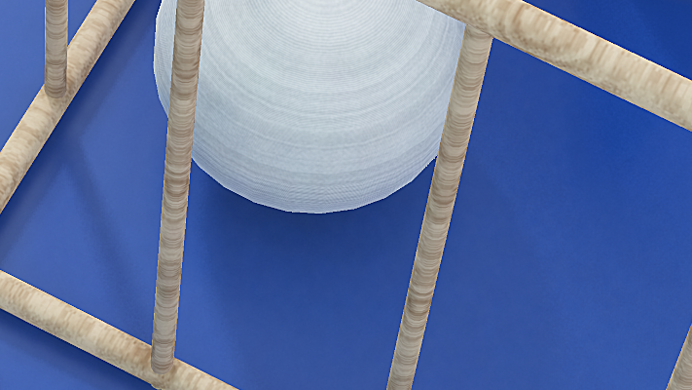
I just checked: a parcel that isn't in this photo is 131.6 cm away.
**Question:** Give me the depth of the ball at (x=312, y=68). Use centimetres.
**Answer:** 70.3 cm

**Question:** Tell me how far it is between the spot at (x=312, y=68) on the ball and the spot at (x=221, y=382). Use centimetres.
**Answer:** 7.1 cm

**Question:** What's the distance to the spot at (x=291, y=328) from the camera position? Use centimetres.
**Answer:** 74.4 cm

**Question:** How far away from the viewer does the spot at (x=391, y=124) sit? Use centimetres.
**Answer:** 71.1 cm

